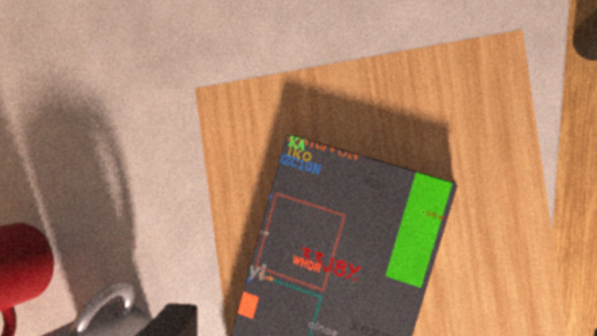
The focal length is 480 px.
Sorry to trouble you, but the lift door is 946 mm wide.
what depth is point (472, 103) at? 350 mm
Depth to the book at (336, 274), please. 361 mm
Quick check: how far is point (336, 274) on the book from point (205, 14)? 239 mm
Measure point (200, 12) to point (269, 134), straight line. 119 mm
